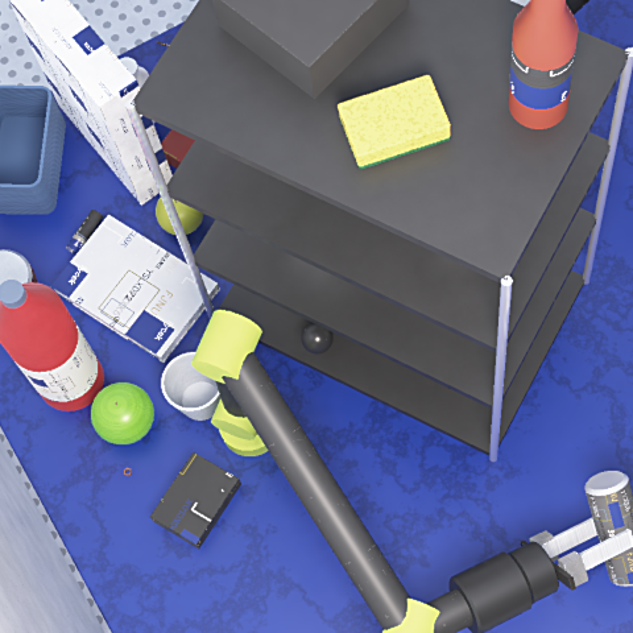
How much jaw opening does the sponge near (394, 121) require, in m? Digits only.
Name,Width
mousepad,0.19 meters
0.07
